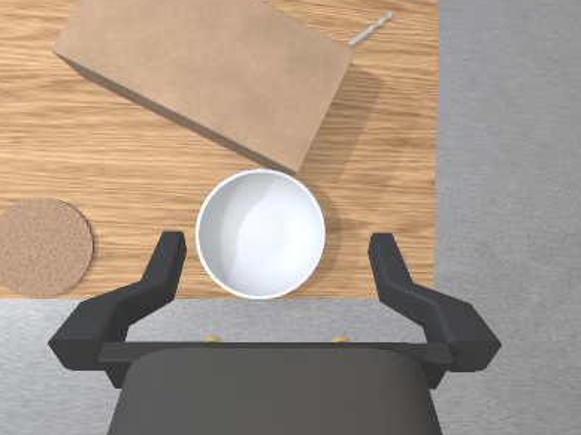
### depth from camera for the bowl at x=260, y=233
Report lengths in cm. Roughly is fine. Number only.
37

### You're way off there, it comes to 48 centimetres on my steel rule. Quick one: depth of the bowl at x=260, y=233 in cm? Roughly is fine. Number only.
48

